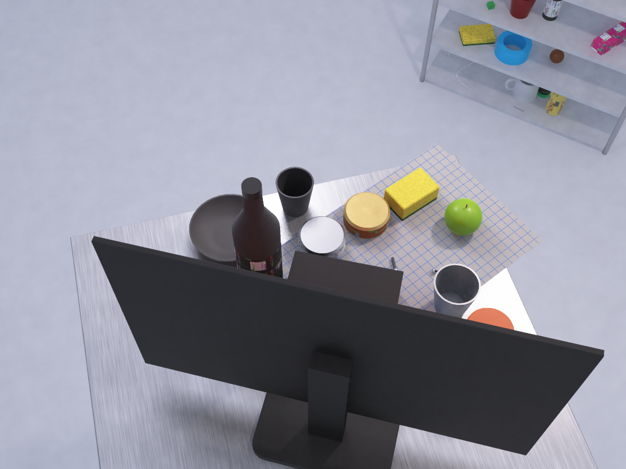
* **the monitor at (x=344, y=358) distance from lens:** 104 centimeters
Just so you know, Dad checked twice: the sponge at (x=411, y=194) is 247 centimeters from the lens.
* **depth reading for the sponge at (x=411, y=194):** 247 centimeters
